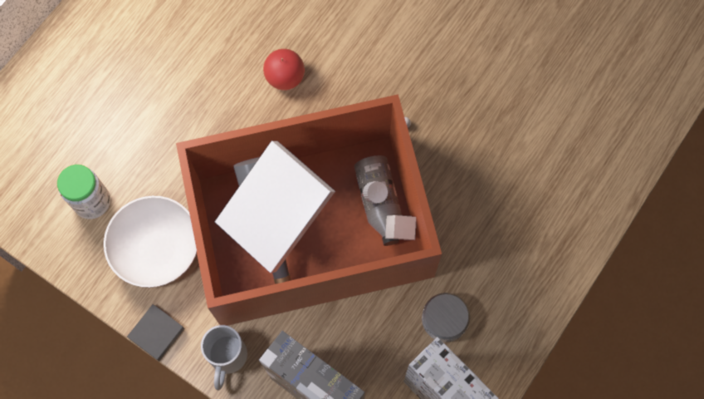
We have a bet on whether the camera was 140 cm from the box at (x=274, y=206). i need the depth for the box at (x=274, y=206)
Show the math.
Actual size: about 14.0 cm
Edges: (242, 183), (306, 230)
Size in the image = sqrt((306 - 242)^2 + (230 - 183)^2) = 79 px
Focal length: about 990 px
Distance from the camera = focal length * actual size / size in the image = 990 * 14.0 / 79 = 175.4 cm
